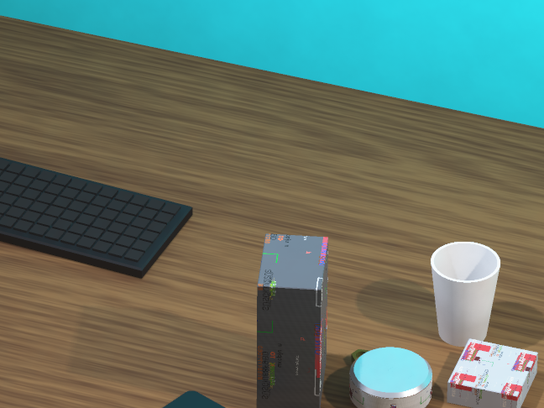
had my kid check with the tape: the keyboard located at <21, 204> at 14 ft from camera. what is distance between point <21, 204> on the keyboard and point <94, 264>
roughly 0.4 ft

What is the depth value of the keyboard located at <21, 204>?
14 ft

